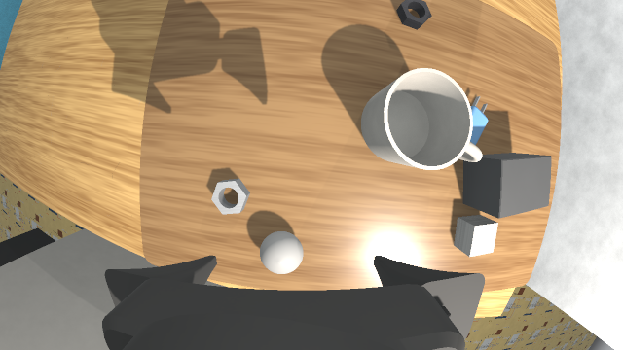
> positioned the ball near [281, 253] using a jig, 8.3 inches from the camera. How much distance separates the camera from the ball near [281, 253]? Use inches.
8.3 inches.
